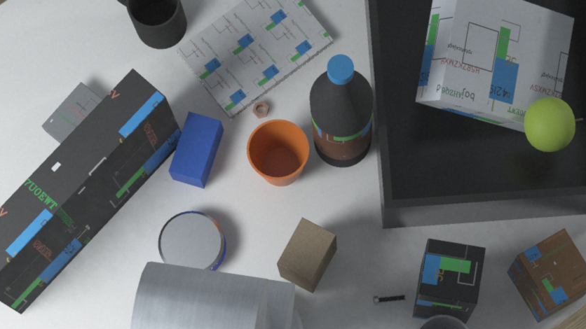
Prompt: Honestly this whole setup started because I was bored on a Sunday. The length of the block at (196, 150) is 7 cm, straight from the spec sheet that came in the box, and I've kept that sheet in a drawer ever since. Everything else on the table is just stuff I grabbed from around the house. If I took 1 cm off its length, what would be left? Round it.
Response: 6 cm

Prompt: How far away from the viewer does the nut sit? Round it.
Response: 145 cm

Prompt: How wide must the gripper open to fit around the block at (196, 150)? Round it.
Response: 4 cm

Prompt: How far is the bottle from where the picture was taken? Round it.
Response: 128 cm

